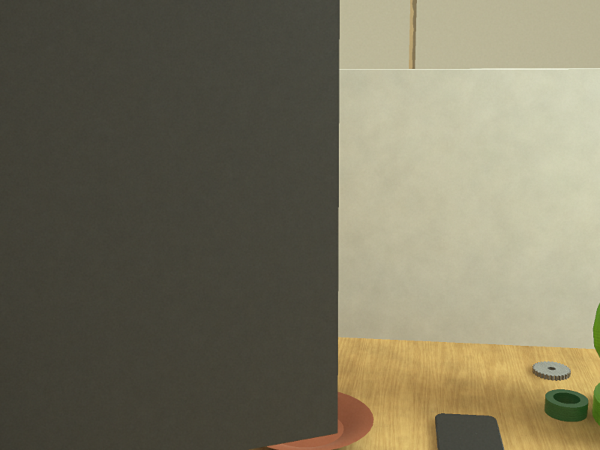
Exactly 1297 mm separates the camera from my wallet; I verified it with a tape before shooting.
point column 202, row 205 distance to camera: 550 mm
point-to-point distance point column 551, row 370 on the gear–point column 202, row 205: 708 mm
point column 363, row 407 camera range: 960 mm
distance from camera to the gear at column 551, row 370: 1084 mm
